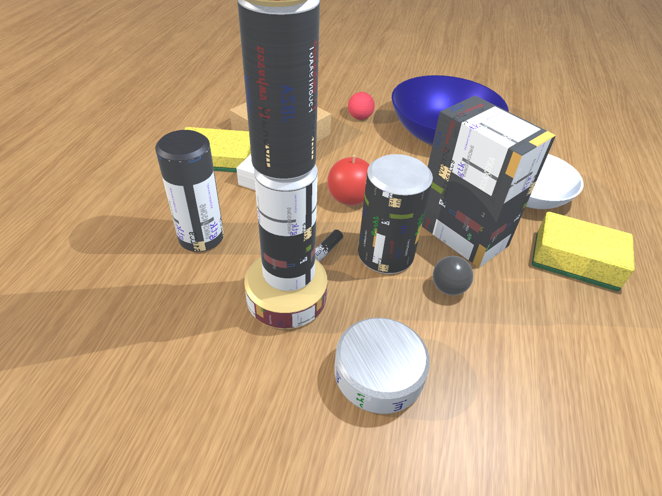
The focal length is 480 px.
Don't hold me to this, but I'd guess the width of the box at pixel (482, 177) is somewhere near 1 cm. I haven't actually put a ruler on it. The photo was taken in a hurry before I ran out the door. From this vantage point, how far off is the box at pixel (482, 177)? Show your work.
Physical size ≈ 11.6 cm
Opposite edges: (429, 161), (526, 202)
Size in pixels = √((526 − 429)² + (202 − 161)²) = 105 px
Depth = focal length × physical size / size in pixels = 480 × 11.6 / 105 = 53.0 cm
